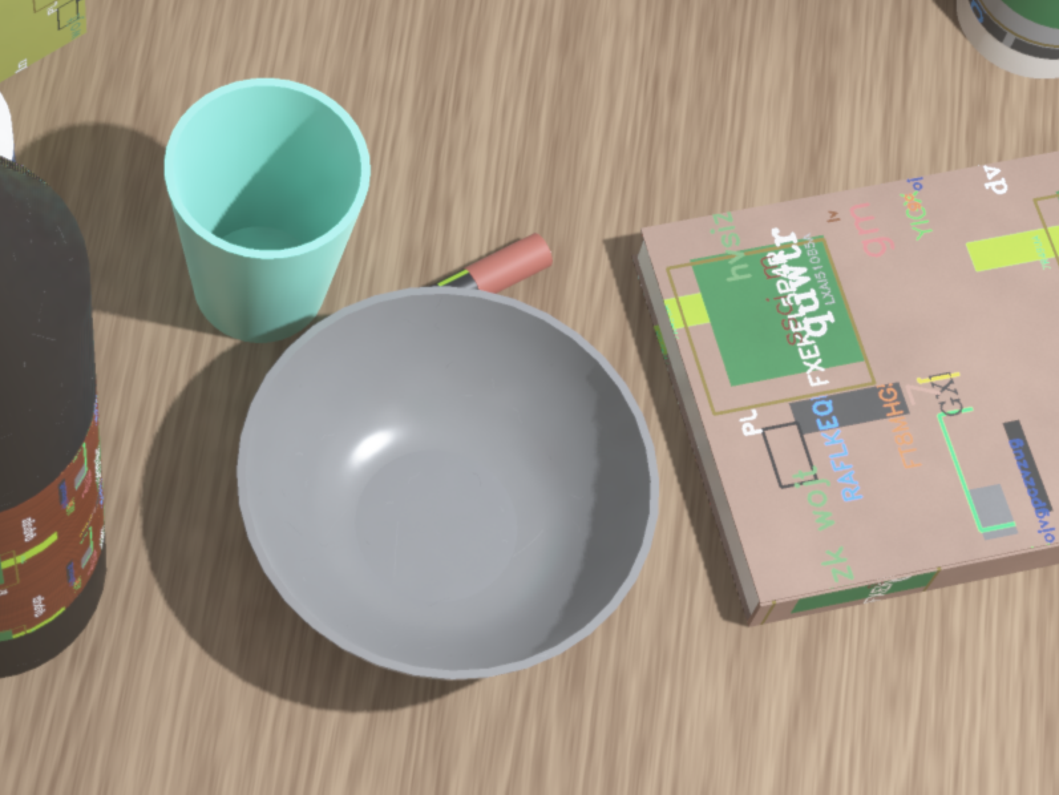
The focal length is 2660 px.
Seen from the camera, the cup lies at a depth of 101.3 cm.
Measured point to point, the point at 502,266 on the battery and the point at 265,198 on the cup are 9.4 cm apart.
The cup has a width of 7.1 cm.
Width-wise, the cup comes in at 7.1 cm.
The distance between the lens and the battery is 101.6 cm.
